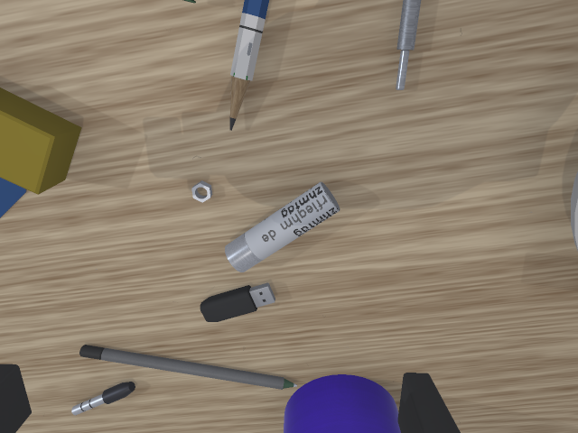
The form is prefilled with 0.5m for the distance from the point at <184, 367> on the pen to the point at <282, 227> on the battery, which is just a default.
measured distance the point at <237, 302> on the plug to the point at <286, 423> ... 0.09m
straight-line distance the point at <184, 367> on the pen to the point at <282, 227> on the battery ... 0.12m
